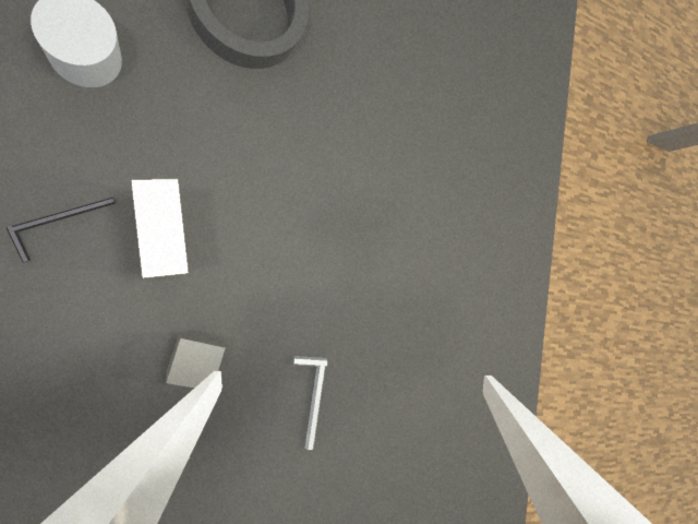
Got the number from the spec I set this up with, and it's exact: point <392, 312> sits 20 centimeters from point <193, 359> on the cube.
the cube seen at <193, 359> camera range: 32 centimeters
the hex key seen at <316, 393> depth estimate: 39 centimeters
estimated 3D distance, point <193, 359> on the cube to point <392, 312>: 20 centimeters
